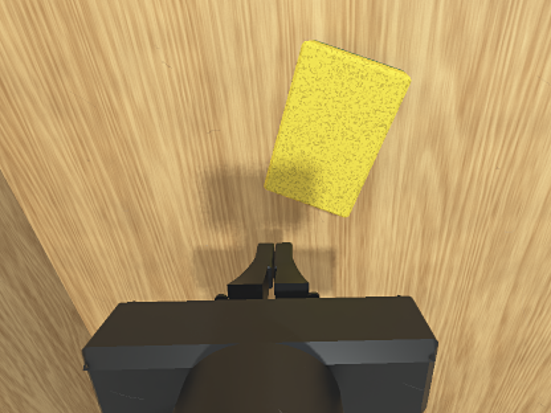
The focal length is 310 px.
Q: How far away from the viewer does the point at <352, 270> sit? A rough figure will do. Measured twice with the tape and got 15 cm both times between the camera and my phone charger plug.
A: approximately 27 cm
